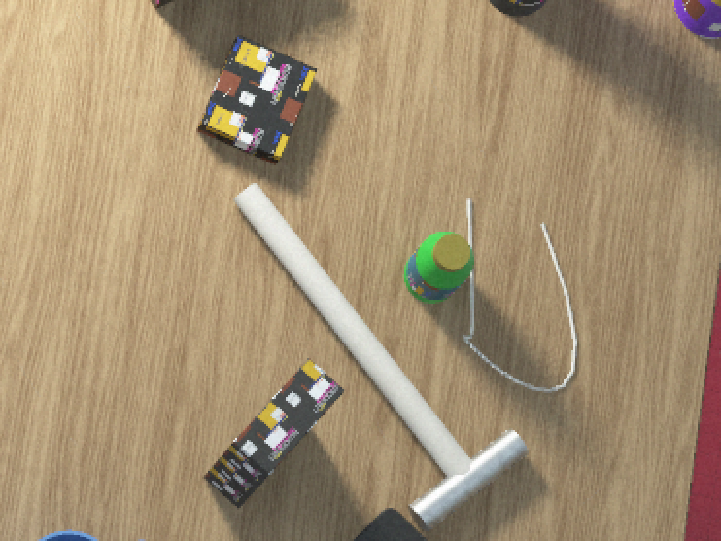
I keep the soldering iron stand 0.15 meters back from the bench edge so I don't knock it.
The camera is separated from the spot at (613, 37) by 5.05 meters.
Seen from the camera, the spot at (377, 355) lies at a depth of 4.93 meters.
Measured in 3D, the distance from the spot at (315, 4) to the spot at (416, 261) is 0.25 meters.
